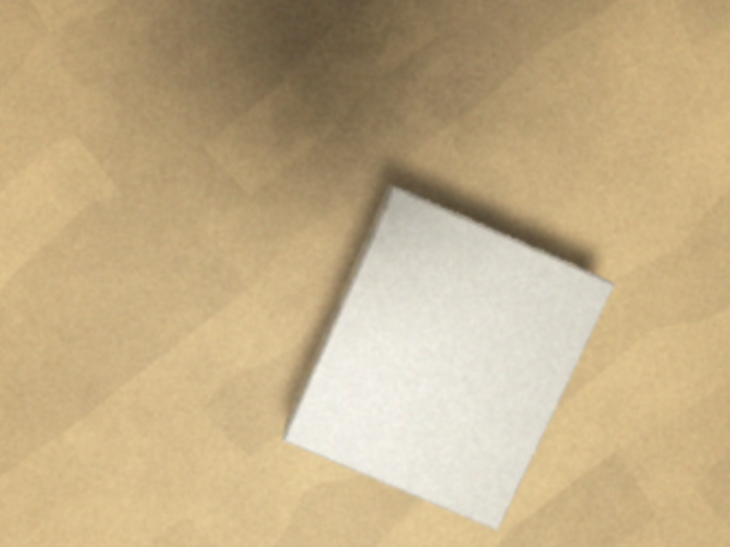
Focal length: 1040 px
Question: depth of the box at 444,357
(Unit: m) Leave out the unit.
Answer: 0.274

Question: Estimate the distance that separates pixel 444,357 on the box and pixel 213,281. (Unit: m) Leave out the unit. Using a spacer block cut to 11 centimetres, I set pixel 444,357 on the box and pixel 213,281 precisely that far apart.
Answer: 0.11

